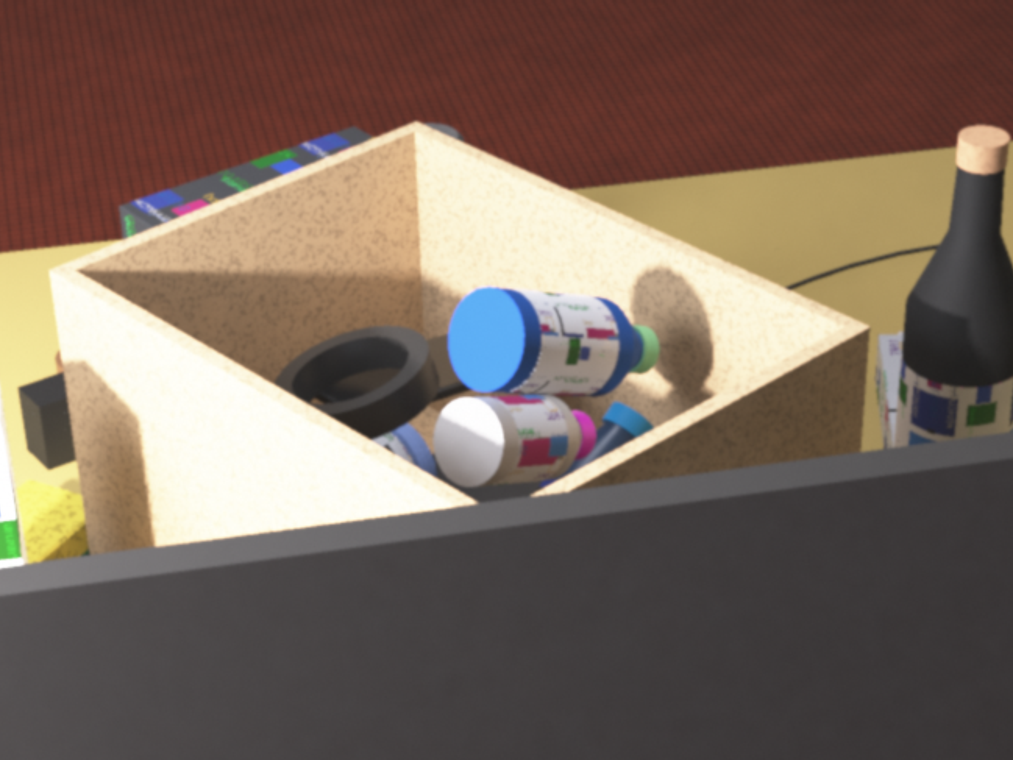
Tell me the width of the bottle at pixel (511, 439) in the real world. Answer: 0.05 m
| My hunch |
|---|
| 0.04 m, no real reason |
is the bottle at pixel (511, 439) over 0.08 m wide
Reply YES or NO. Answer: NO
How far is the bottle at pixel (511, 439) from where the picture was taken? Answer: 1.41 m
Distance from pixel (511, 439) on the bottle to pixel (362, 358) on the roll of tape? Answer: 0.19 m
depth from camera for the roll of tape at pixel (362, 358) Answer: 1.57 m
